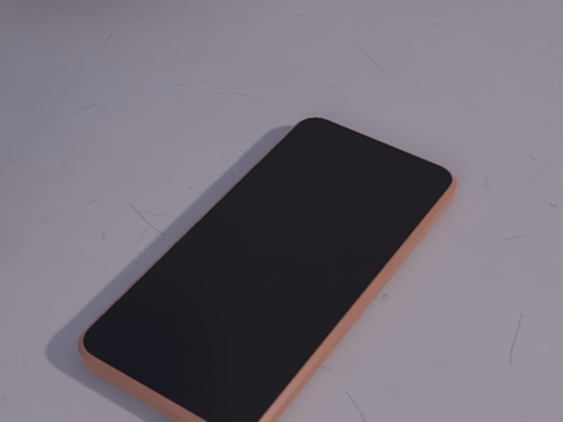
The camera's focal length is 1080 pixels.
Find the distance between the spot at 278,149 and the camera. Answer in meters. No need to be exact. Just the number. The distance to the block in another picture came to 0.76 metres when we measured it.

0.42

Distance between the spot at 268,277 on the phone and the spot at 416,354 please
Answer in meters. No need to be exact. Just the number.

0.06

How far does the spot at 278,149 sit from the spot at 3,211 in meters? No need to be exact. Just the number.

0.11

